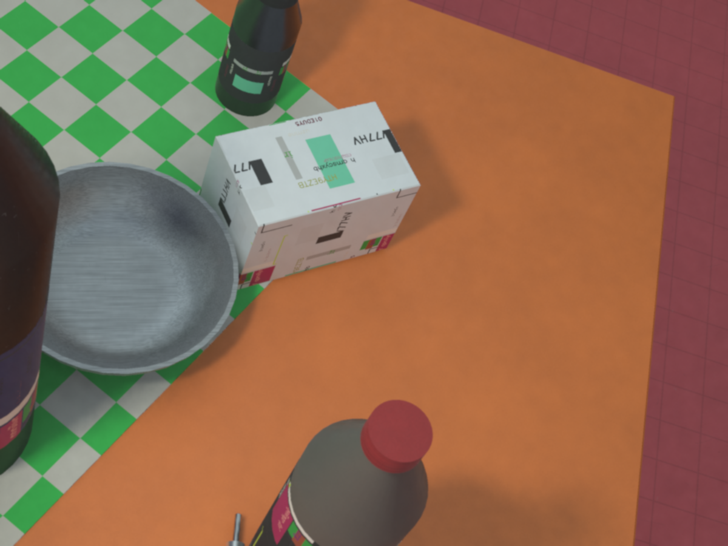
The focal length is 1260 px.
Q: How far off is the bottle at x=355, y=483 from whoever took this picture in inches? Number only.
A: 22.7
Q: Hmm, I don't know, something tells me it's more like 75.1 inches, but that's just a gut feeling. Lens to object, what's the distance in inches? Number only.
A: 22.7
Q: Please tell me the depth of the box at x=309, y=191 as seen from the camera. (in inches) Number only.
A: 29.9
